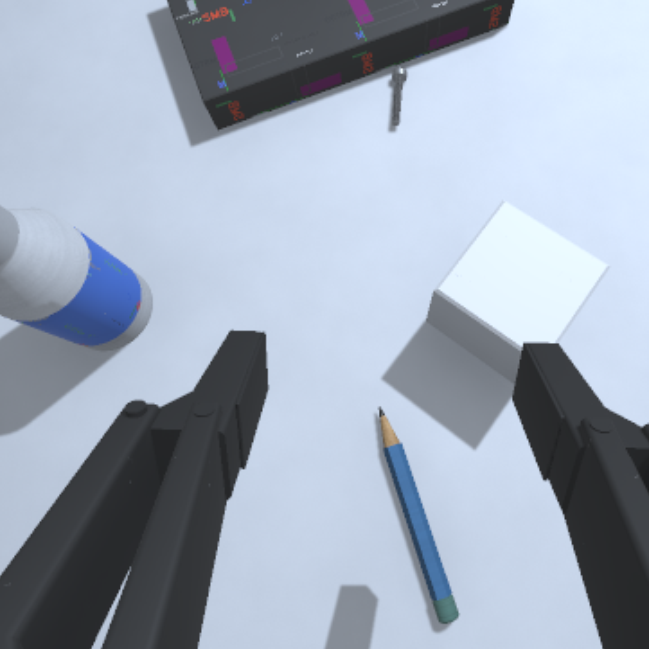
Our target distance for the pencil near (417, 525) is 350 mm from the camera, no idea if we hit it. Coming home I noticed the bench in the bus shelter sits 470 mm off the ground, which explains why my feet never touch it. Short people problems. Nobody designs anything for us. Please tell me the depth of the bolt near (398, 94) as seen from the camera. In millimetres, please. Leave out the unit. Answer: 321
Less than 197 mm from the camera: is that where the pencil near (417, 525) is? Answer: no
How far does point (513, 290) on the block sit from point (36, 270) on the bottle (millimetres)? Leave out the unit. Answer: 205
